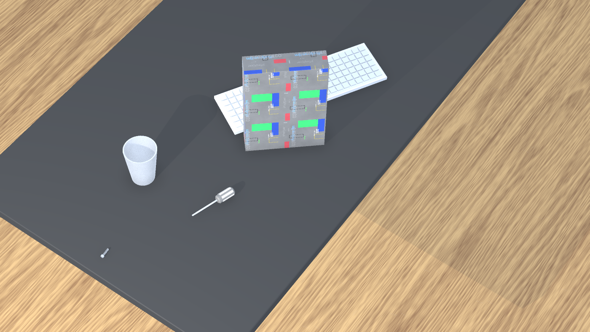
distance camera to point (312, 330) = 3.68 m.
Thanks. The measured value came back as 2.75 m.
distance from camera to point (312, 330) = 2.75 m.
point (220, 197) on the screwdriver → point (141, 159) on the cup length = 0.17 m.
